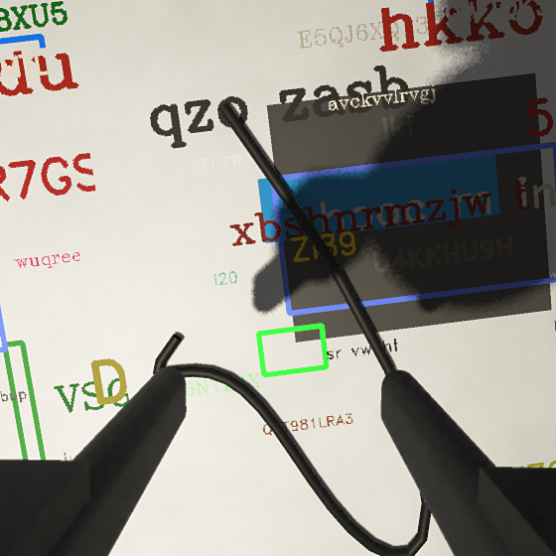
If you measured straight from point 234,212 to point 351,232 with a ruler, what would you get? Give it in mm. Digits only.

61

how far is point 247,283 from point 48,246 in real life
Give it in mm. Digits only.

104

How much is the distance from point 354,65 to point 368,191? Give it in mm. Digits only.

63

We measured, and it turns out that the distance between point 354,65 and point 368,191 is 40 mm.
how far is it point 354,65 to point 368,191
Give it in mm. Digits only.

40

